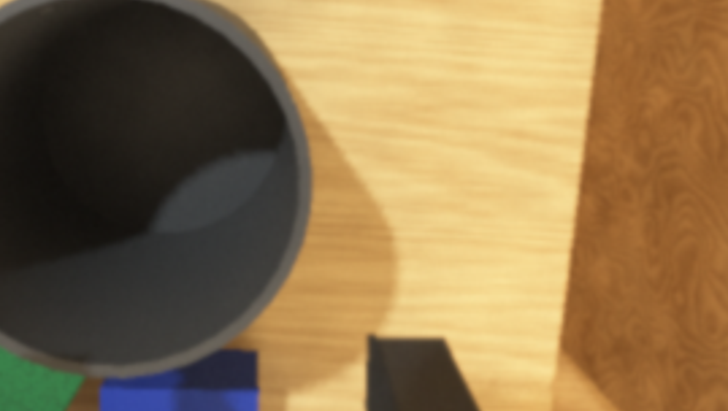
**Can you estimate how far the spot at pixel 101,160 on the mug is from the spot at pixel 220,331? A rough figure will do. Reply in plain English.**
Taking depth into account, the spot at pixel 101,160 on the mug and the spot at pixel 220,331 are 0.11 m apart.

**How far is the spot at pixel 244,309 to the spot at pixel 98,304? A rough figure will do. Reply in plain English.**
Between the spot at pixel 244,309 and the spot at pixel 98,304, the distance is 0.05 m.

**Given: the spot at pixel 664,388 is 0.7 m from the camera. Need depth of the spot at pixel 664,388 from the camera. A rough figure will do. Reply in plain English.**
The z-distance from the camera to the spot at pixel 664,388 is 0.7 m.

